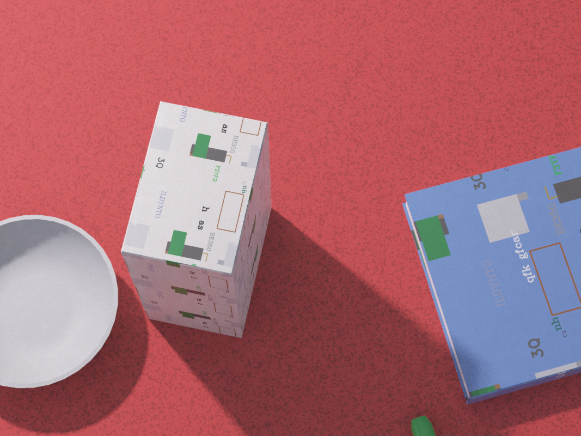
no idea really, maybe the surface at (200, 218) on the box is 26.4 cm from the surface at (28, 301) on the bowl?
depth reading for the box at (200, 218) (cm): 79.6
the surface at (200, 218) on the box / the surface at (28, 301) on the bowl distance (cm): 20.2
